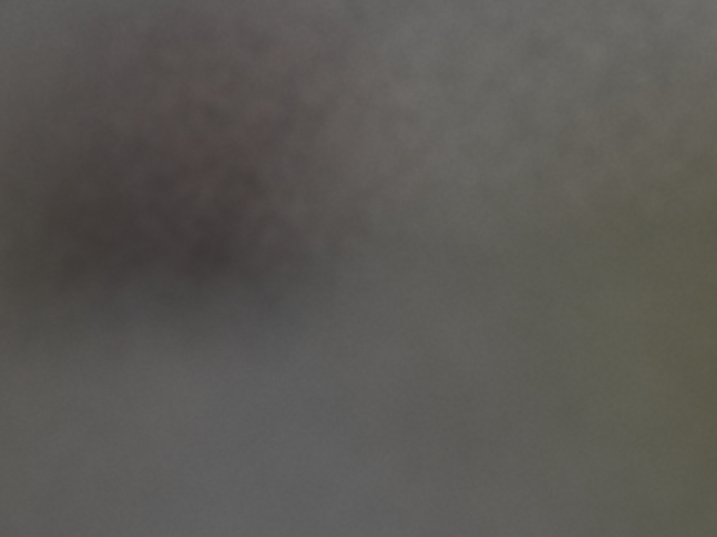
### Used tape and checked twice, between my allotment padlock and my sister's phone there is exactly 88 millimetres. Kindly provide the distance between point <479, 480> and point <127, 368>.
My estimate is 78 millimetres.

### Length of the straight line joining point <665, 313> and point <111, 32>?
Looks like 123 millimetres.

